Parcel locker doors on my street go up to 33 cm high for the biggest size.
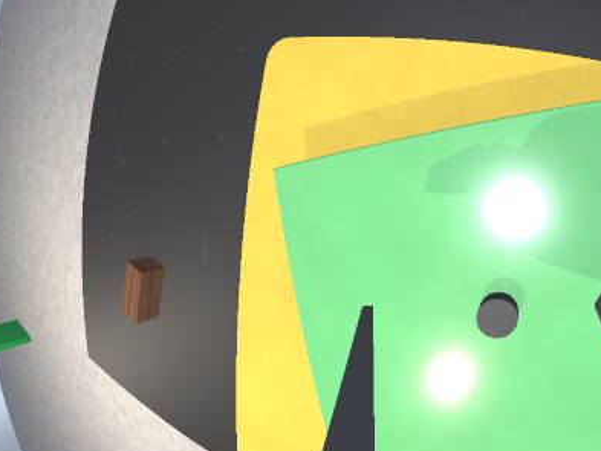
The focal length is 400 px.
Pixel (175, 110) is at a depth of 31.5 cm.
